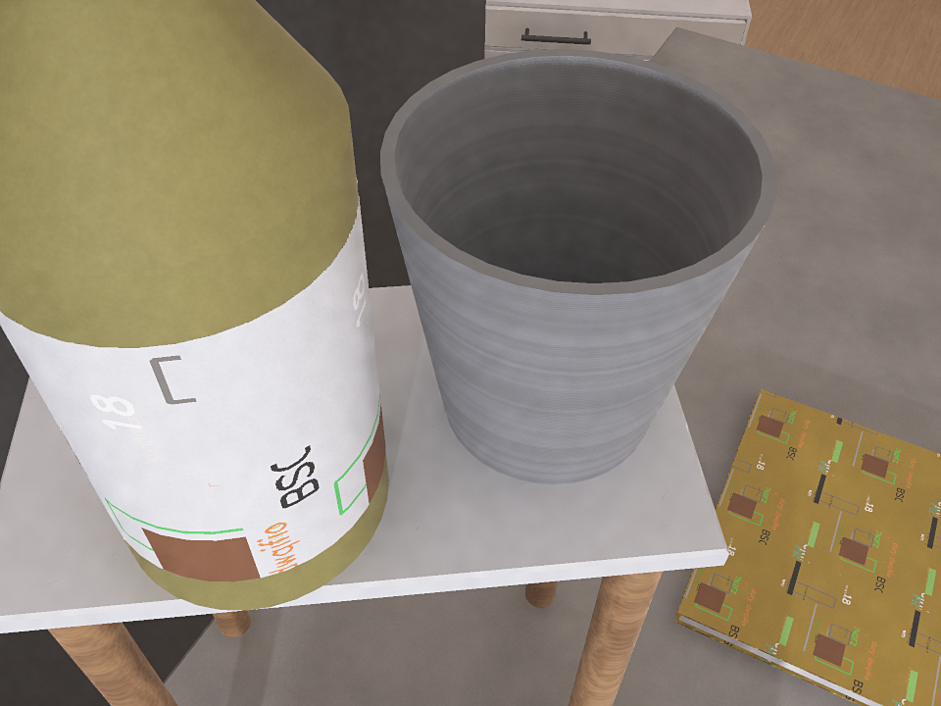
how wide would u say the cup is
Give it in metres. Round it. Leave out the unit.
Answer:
0.08
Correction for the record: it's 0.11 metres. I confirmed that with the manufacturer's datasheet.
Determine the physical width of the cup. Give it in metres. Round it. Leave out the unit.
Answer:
0.11
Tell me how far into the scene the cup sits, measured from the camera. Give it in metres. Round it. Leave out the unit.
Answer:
0.34
